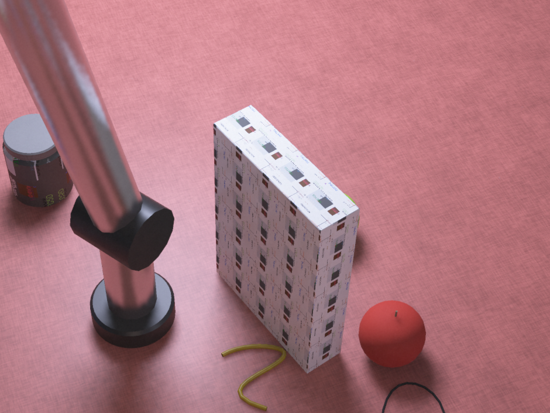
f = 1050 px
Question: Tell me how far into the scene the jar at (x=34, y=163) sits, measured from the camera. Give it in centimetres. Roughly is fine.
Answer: 143 cm

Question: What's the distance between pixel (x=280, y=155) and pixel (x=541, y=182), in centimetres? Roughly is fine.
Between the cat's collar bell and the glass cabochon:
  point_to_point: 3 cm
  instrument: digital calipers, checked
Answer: 54 cm

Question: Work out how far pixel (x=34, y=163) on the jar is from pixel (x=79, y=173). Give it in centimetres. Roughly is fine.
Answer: 36 cm

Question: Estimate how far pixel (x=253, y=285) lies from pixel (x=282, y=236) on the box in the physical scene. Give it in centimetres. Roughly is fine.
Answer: 16 cm

